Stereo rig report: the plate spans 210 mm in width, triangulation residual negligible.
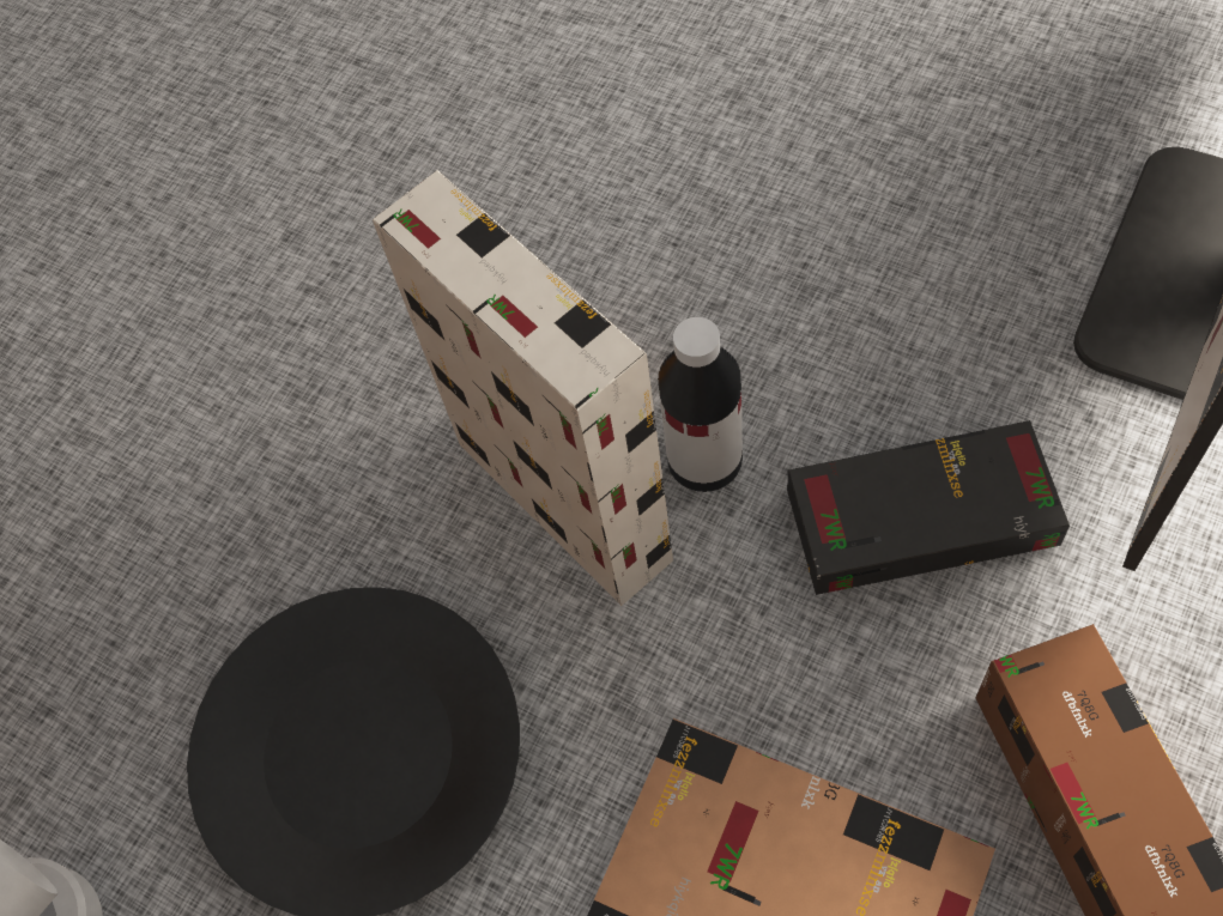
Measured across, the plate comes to 210 mm.
